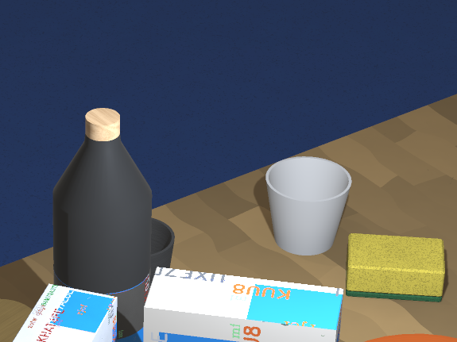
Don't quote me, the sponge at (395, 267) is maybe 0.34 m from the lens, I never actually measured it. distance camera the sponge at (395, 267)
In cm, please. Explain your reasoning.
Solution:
Physical span ≈ 9.9 cm
Edges: (347, 264), (444, 270)
Apparent span = √((444 - 347)² + (270 - 264)²) = 97 px
Focal length ≈ 2030 px
Depth = focal length × physical span / apparent span = 2030 × 9.9 / 97 = 207.2 cm
